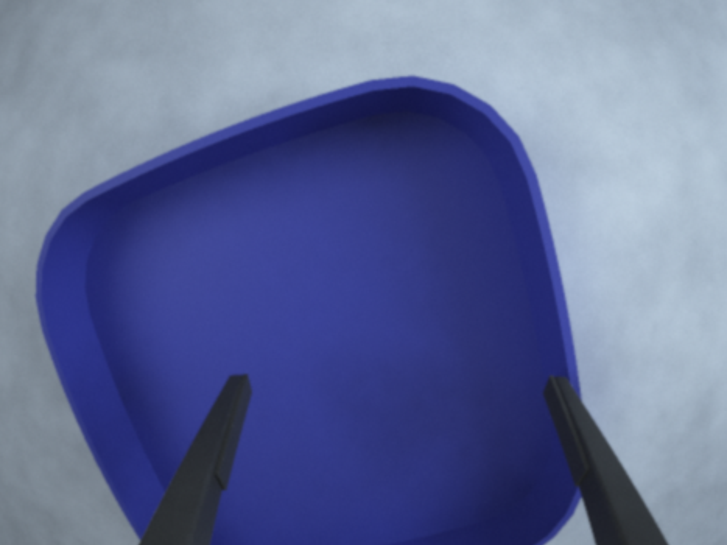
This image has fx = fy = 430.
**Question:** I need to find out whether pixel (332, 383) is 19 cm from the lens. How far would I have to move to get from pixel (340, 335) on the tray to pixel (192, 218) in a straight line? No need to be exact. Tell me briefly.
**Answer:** I get 7 cm.

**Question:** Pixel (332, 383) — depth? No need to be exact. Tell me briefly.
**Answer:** The camera is 16 cm from pixel (332, 383).

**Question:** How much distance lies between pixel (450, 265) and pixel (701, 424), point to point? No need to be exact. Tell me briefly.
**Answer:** Close to 16 cm.

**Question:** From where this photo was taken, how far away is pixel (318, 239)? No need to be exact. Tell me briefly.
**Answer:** 16 cm, roughly.

